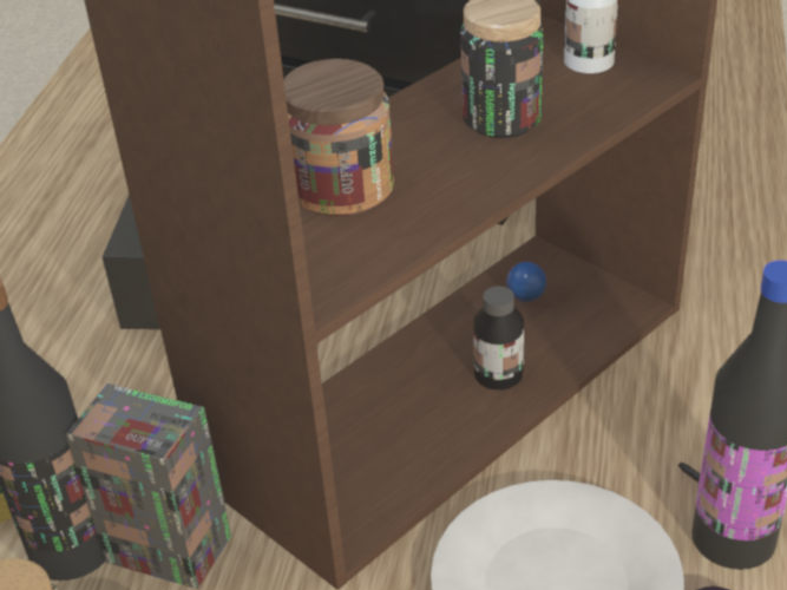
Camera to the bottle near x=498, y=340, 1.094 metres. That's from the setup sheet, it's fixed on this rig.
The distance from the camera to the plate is 0.981 metres.
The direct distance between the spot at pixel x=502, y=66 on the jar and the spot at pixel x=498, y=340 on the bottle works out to 0.253 metres.
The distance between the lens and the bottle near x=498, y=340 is 1.094 metres.
